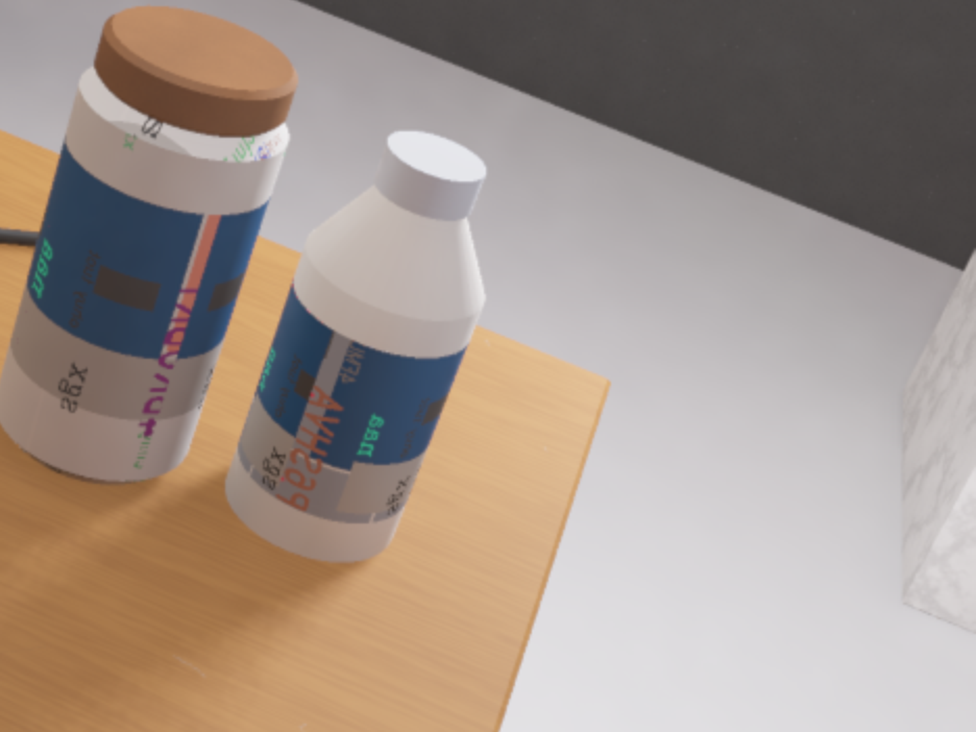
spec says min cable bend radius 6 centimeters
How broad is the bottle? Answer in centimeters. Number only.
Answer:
5.4
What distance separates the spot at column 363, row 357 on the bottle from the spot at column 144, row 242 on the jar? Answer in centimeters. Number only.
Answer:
7.1
